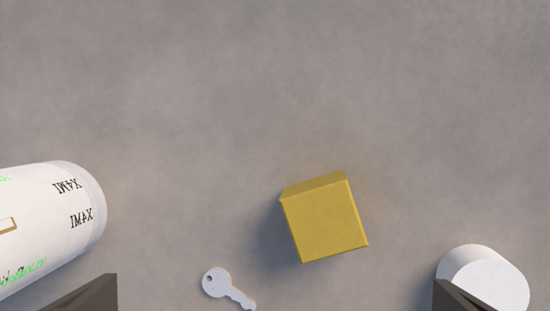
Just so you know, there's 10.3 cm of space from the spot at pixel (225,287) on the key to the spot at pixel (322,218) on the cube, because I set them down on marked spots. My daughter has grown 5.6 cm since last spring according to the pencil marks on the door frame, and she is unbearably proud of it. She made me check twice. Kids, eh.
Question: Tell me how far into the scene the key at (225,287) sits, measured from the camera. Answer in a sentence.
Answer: That's 26.8 cm.

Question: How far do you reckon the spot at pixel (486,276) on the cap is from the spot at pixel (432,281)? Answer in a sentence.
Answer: It comes to 3.8 cm.

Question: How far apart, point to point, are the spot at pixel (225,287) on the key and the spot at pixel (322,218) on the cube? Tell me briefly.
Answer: Straight line: 10.3 cm.

